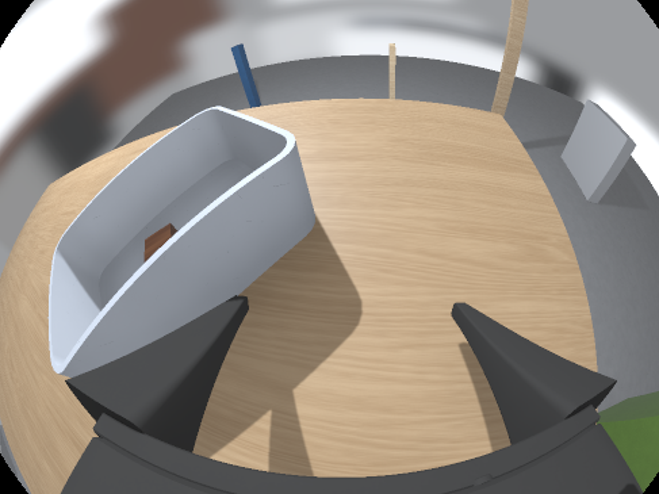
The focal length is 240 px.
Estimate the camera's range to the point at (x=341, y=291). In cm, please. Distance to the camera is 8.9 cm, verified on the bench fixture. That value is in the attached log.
8.9 cm
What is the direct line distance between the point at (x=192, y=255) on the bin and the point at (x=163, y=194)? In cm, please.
9.1 cm
